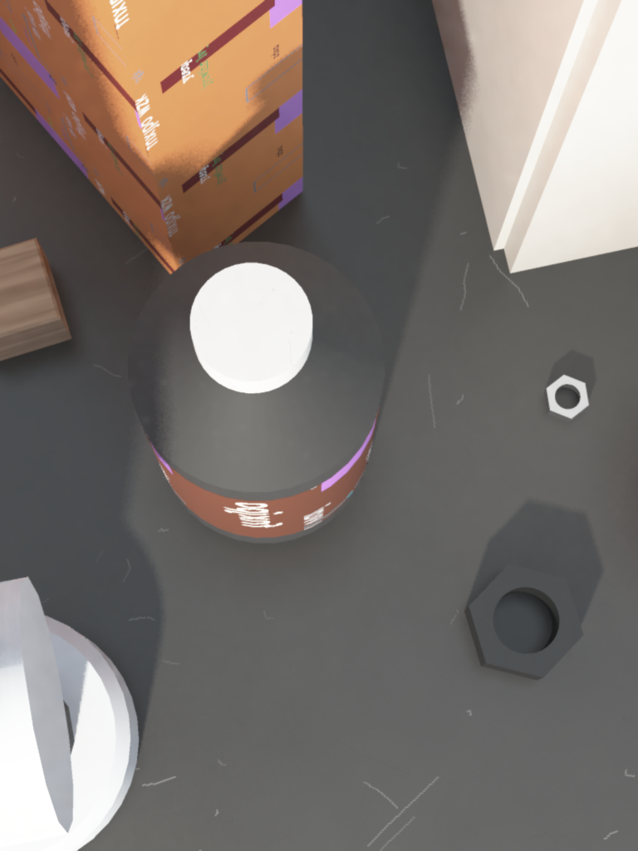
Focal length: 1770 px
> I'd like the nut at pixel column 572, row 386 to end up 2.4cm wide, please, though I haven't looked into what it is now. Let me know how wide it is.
1.6cm.
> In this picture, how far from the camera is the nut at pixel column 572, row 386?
58.3cm.
